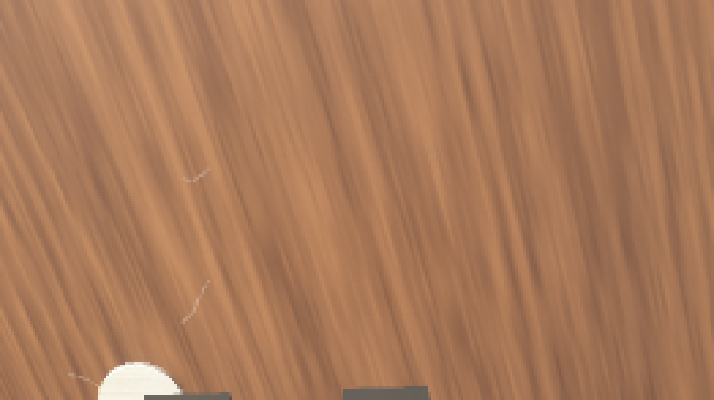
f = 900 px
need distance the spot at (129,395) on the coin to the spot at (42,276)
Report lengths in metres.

Approximately 0.035 m

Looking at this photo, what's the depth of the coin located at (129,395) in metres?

Approximately 0.211 m

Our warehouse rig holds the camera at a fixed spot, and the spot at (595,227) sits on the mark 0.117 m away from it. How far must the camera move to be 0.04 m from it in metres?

0.077 m

